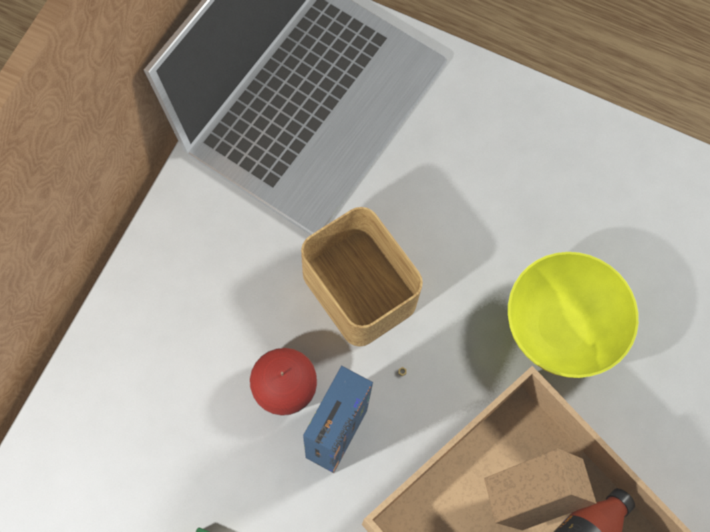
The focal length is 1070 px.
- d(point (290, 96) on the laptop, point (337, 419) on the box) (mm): 484
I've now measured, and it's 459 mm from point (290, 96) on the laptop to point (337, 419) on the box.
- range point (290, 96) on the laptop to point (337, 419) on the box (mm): 459
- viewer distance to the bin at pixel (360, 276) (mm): 1265
